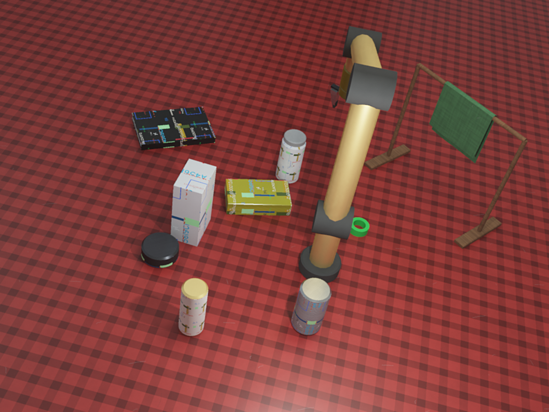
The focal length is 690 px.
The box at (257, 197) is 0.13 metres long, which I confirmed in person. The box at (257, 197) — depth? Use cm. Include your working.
Actual size = 13.0 cm (your figure)
Edges: (225, 196), (290, 197)
Size in the image = √((290 - 225)² + (197 - 196)²) = 65 px
Depth = focal length × actual size / size in the image = 690 × 13.0 / 65 = 138.0 cm
